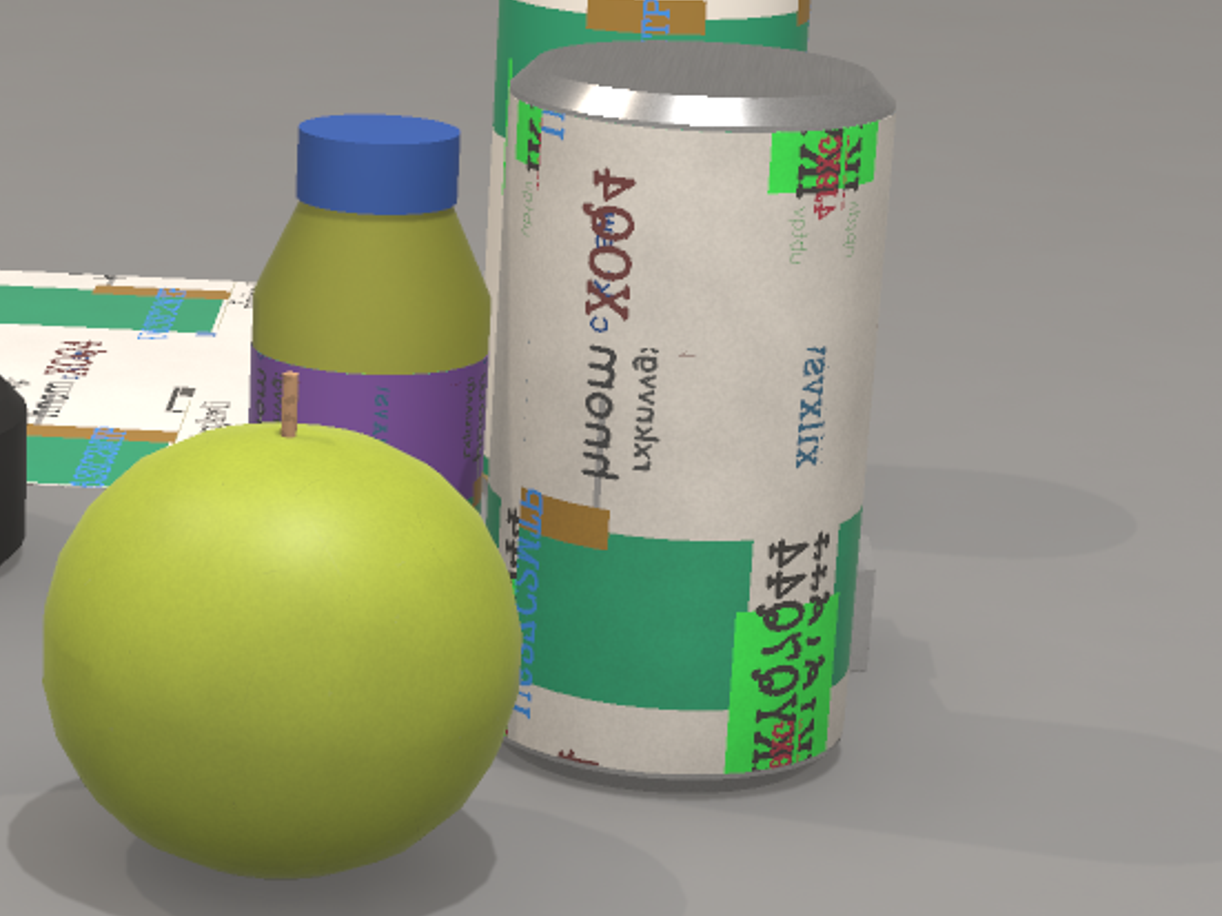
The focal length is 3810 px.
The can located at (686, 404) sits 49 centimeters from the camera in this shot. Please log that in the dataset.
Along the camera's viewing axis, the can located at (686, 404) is 49 centimeters out.
